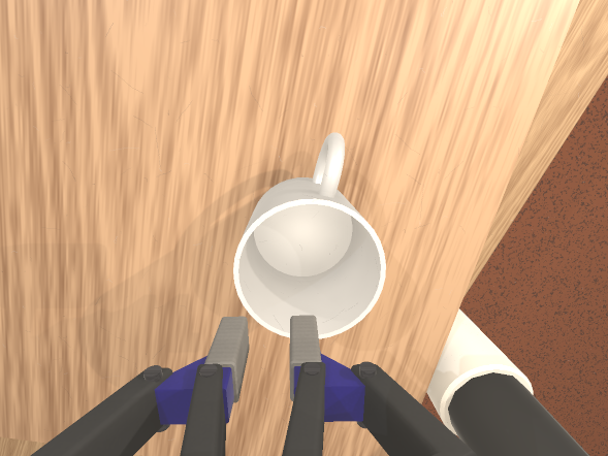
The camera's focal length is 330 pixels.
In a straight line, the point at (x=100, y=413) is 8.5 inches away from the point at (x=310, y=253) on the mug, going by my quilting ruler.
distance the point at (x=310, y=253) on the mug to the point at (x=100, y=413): 8.5 inches.
